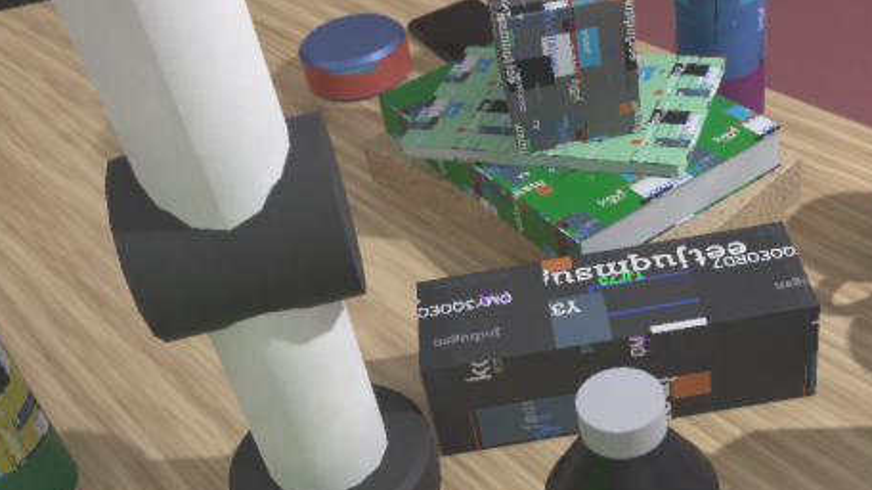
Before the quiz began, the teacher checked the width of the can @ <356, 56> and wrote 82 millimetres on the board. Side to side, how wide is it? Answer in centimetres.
8.2 cm
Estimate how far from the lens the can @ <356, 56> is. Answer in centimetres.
Approximately 85.2 cm
